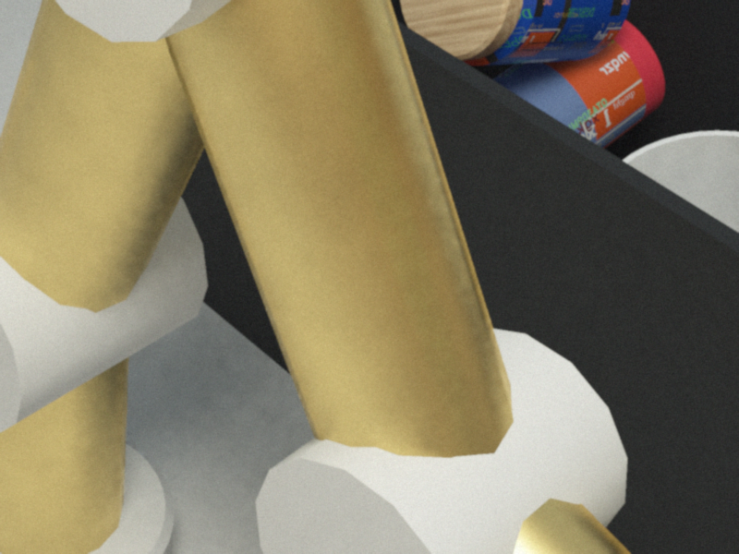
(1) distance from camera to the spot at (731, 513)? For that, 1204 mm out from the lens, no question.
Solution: 1204 mm
